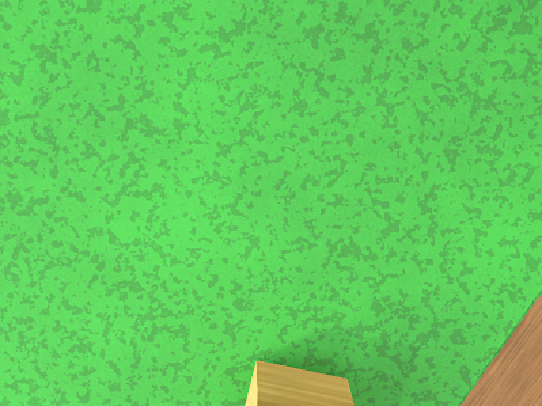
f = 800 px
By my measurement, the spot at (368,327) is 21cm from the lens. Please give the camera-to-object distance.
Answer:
21cm
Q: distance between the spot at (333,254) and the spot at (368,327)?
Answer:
about 2.3cm
